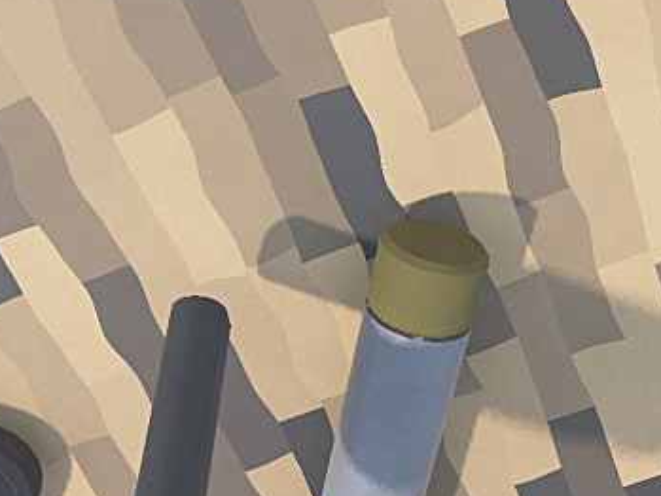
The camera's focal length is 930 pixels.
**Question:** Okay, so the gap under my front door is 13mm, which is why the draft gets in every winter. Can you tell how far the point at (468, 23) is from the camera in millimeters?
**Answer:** 126mm.

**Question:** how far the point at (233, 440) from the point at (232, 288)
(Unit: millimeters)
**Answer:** 29mm.

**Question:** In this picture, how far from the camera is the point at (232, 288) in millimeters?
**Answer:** 147mm.

